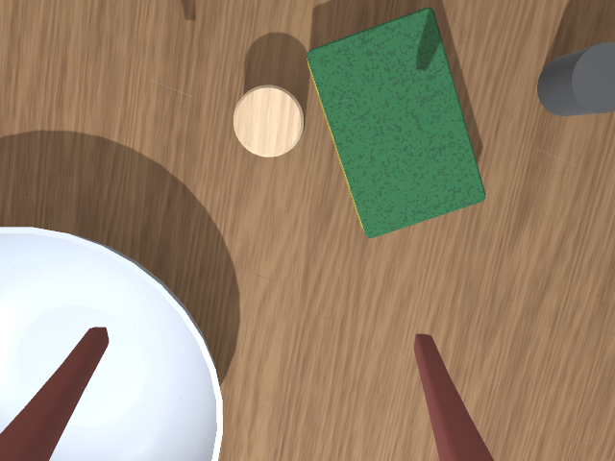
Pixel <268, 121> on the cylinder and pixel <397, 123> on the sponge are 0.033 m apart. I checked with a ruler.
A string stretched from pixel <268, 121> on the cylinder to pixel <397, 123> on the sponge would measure 0.033 m.
